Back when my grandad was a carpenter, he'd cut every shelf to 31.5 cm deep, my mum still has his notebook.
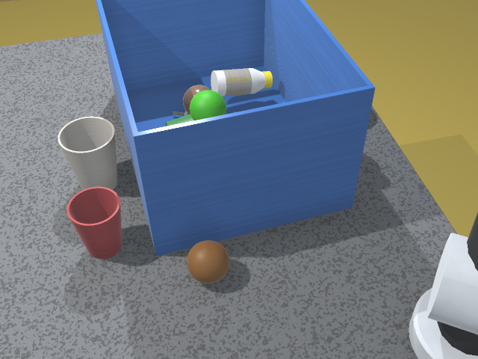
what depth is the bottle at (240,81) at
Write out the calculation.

Actual size ≈ 10.8 cm
Opposite edges: (210, 83), (272, 79)
Size in pixels = √((272 - 210)² + (83 - 79)²) = 62 px
Focal length ≈ 570 px
Distance = focal length · actual size / size in pixels = 570 · 10.8 / 62 = 99.3 cm
